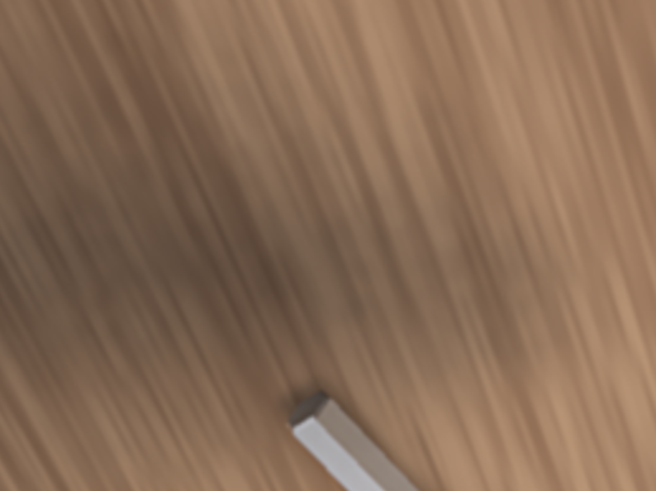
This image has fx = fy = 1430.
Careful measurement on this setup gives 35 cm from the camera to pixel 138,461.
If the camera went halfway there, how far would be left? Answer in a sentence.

That would be 17.5 cm.

